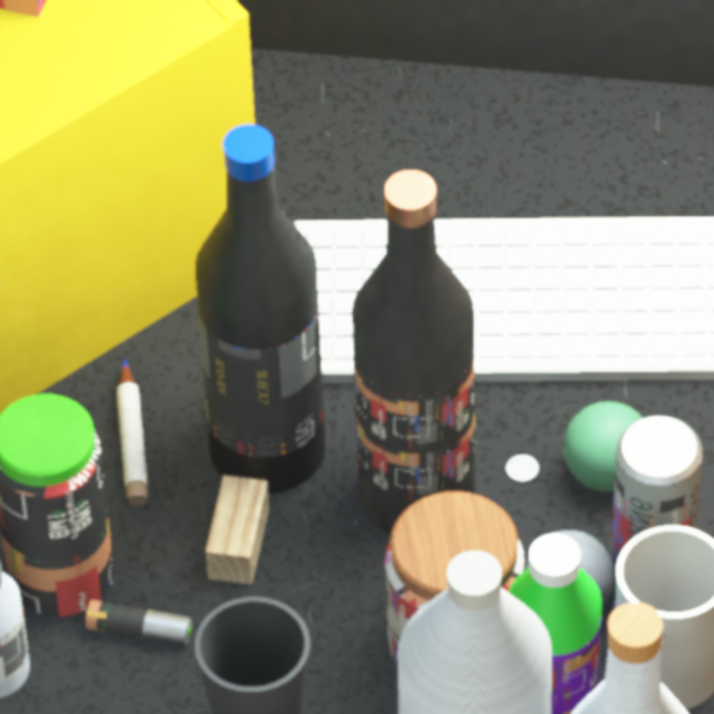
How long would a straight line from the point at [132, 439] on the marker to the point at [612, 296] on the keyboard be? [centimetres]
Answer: 33 centimetres
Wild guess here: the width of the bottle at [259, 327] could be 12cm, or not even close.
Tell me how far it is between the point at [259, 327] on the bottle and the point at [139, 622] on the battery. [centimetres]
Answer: 21 centimetres
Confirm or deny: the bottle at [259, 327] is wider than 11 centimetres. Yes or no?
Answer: no
